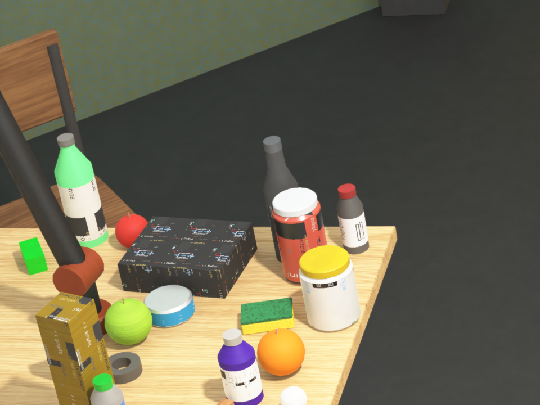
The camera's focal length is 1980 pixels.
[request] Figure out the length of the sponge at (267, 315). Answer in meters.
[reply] 0.09m
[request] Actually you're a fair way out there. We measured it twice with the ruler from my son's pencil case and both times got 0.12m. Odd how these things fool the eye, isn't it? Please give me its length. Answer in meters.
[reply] 0.12m
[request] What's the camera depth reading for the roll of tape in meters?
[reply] 4.36m
